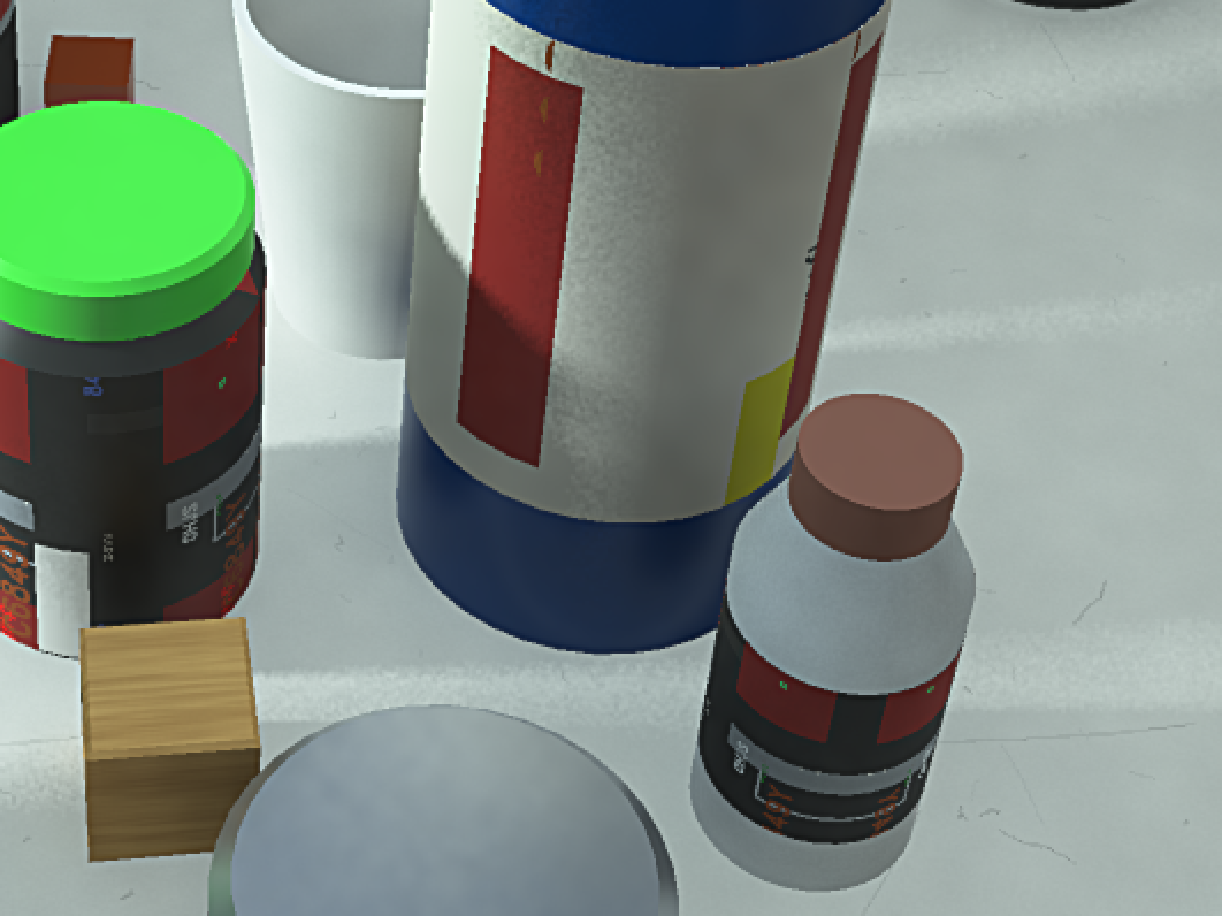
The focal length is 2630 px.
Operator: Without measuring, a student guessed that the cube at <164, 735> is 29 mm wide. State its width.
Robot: 33 mm
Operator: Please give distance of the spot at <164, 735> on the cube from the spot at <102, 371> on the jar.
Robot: 69 mm
